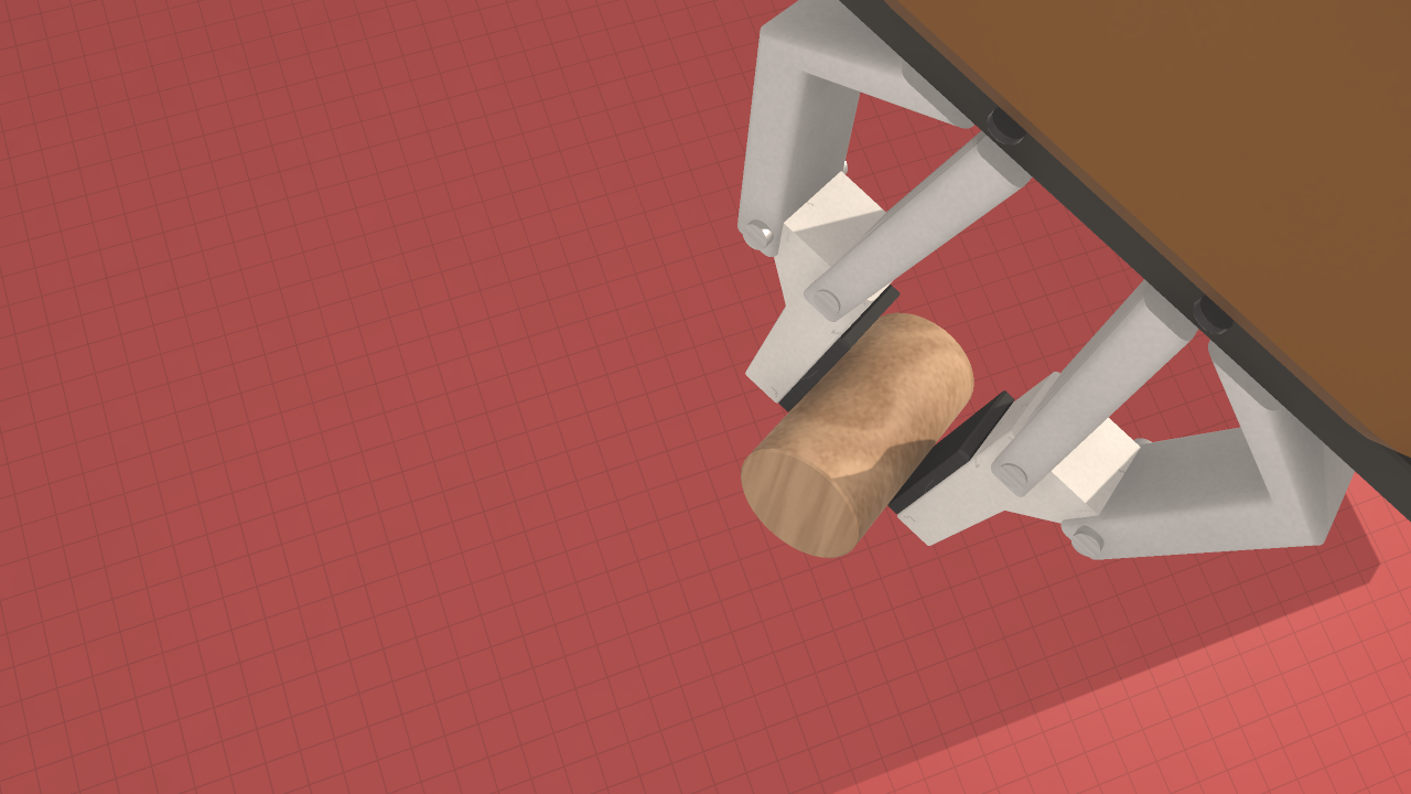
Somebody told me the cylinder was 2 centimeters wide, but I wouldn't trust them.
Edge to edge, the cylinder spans 2.2 centimeters.
